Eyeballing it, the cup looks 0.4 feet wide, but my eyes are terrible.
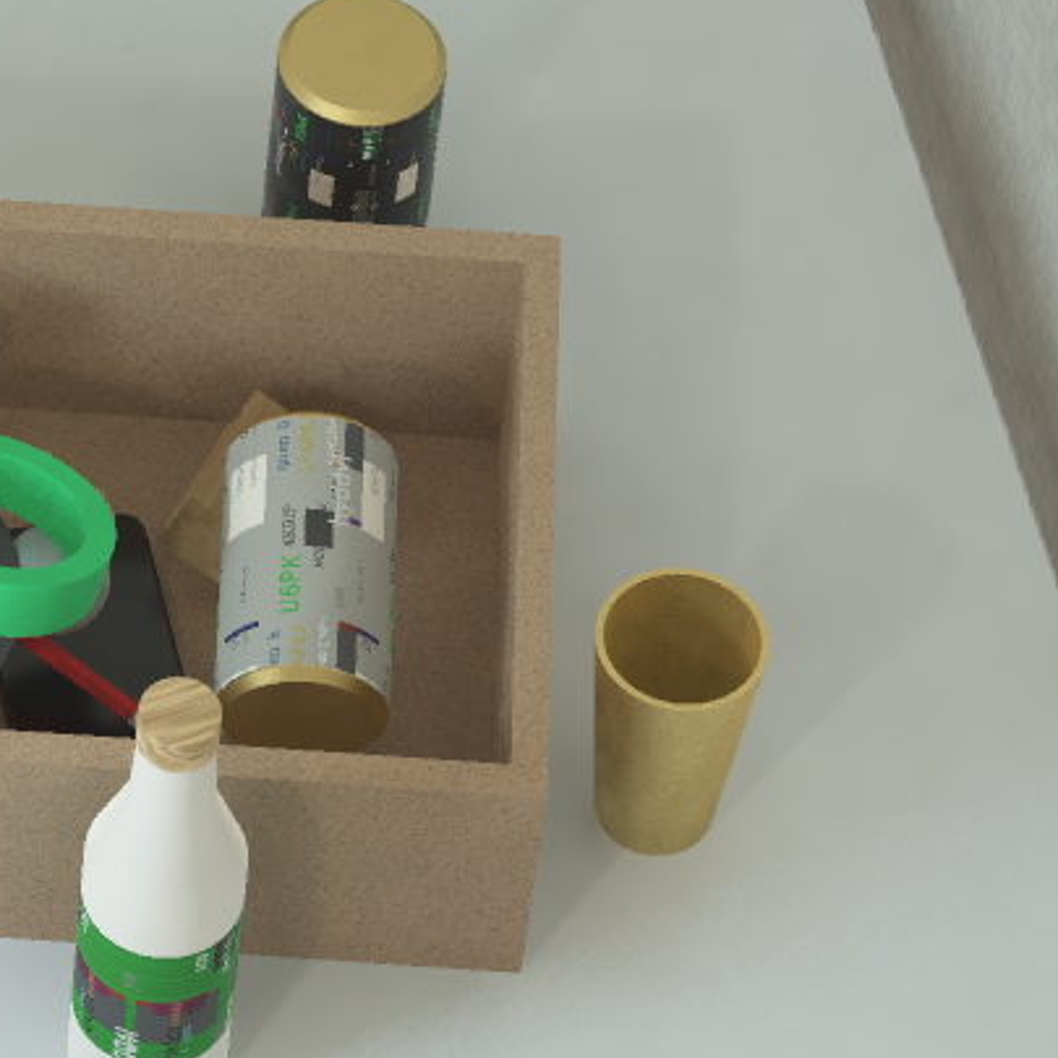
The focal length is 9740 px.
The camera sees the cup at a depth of 11.9 feet.
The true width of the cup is 0.2 feet.
